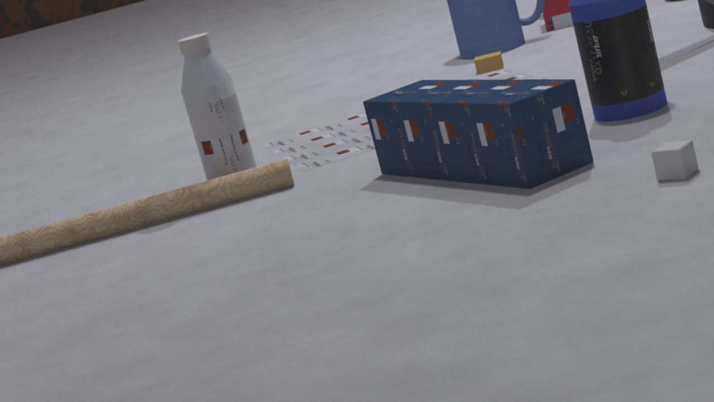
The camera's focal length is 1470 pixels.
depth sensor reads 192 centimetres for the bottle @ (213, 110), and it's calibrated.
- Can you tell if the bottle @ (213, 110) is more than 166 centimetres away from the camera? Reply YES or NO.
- YES
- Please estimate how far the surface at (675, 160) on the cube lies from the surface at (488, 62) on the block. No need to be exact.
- 93 centimetres
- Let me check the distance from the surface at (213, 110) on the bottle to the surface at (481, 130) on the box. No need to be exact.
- 45 centimetres
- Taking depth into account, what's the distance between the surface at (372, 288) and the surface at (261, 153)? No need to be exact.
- 85 centimetres
